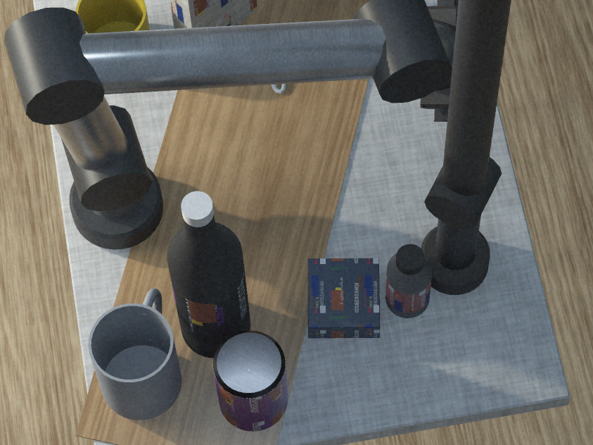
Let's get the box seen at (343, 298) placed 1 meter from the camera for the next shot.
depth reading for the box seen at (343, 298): 2.14 meters.
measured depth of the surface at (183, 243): 1.95 meters.
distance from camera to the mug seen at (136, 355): 2.14 meters.
